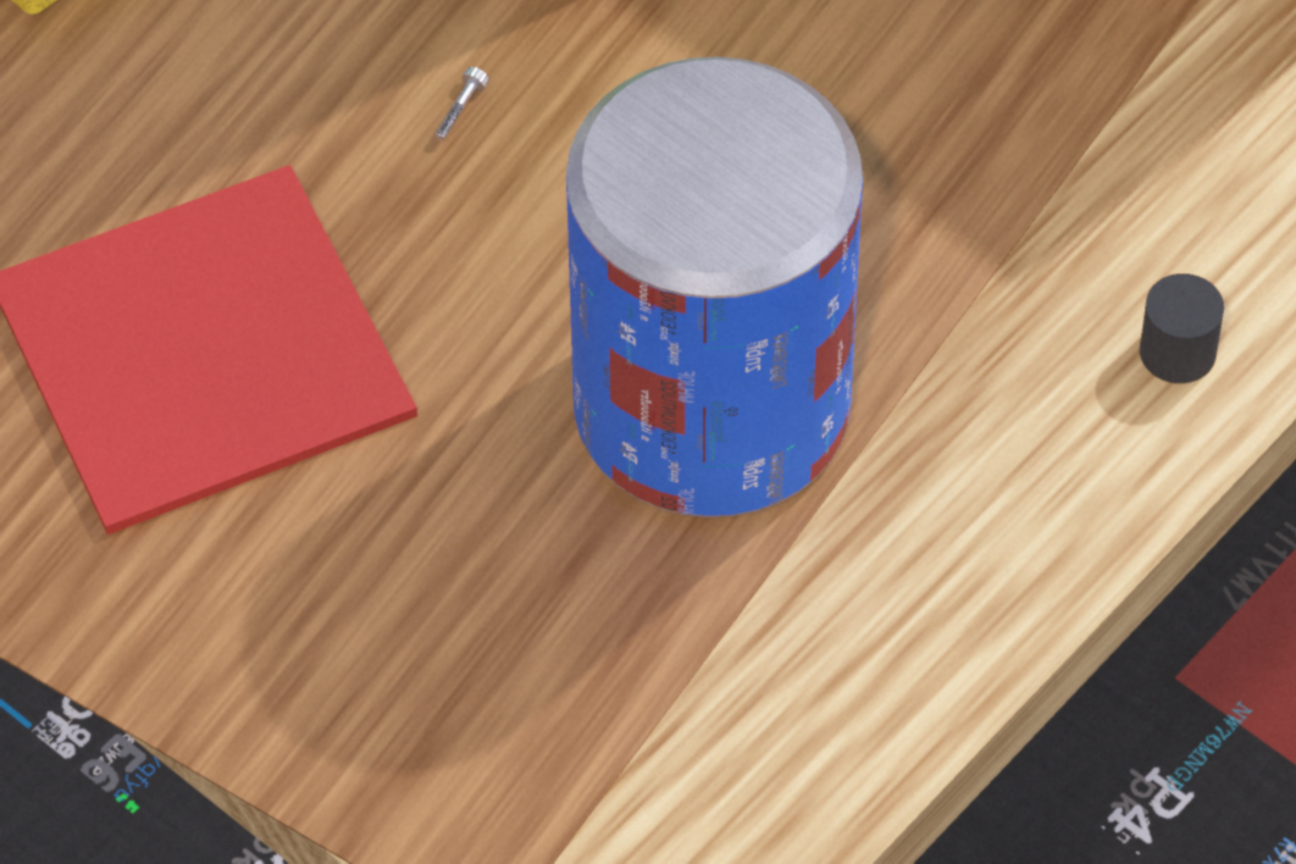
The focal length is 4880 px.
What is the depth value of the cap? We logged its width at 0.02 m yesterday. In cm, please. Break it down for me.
Actual size ≈ 2.0 cm (your figure)
Edges: (1142, 323), (1219, 334)
Size in the image = √((1219 - 1142)² + (334 - 323)²) = 78 px
Distance = focal length × actual size / size in the image = 4880 × 2.0 / 78 = 125.1 cm
